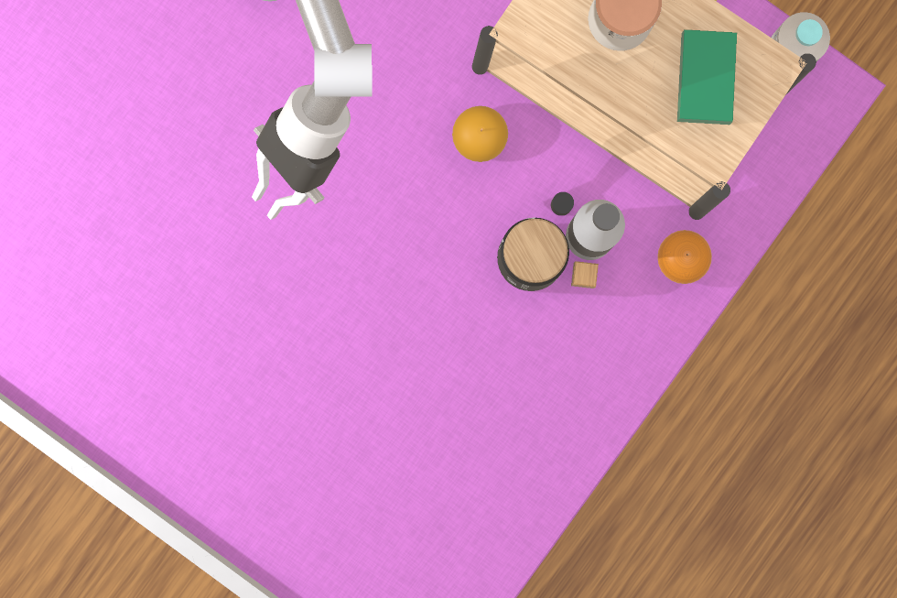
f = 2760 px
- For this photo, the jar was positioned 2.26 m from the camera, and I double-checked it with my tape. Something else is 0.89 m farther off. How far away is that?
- 3.15 m
